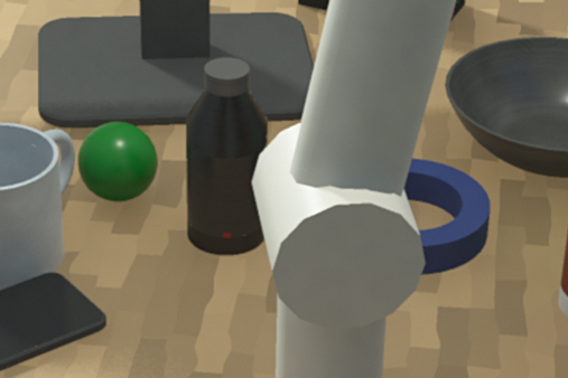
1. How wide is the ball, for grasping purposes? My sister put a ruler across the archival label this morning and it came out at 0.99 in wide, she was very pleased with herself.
The true width of the ball is 2.2 in.
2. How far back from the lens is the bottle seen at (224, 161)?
Relative to the camera, the bottle seen at (224, 161) sits at a depth of 47.3 in.
